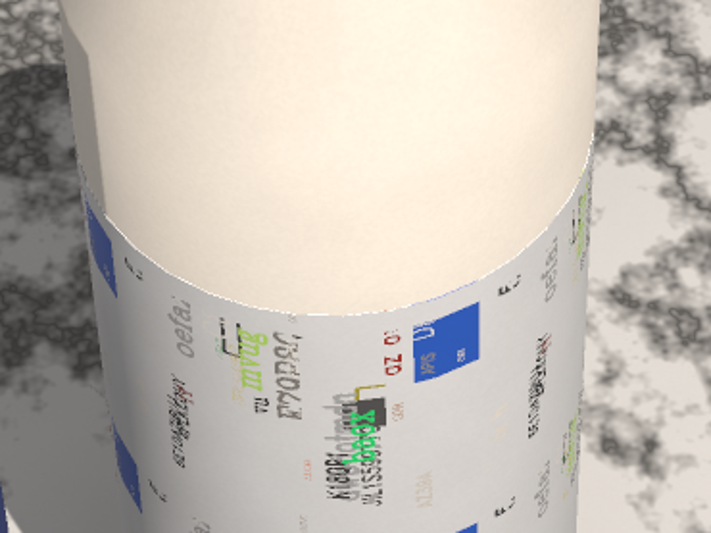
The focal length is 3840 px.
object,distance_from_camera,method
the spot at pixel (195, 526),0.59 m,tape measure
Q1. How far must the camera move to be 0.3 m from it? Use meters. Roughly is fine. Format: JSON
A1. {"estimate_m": 0.29}

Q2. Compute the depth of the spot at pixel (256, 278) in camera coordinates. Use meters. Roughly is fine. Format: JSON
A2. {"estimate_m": 0.53}

